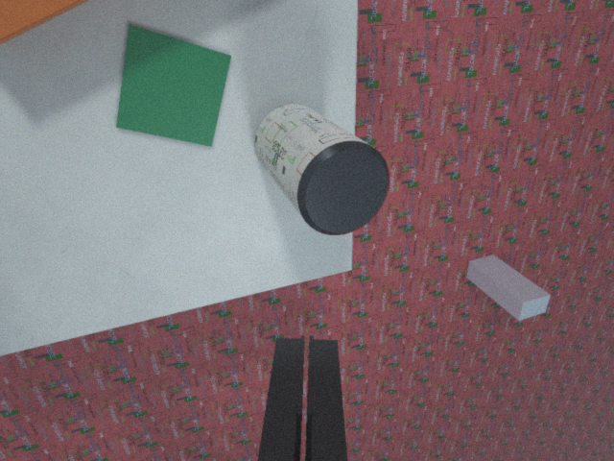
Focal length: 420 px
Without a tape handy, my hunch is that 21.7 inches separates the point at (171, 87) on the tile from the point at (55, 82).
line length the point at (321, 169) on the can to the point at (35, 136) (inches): 8.4
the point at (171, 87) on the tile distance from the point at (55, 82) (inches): 3
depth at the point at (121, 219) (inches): 13.8
